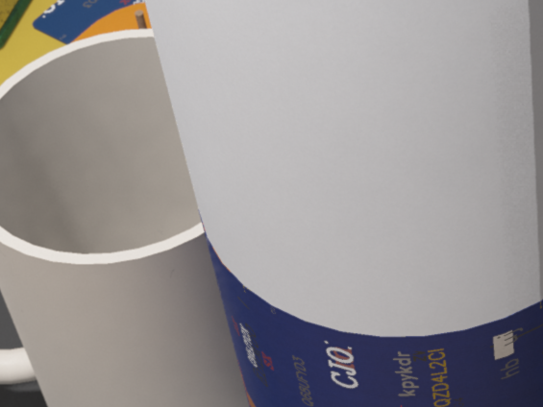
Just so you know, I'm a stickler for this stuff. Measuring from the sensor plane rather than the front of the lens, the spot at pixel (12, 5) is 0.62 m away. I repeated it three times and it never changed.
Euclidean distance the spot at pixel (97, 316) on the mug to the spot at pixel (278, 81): 0.15 m
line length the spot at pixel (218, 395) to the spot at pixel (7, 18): 0.23 m
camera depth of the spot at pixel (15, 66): 0.61 m
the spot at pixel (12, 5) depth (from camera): 0.62 m
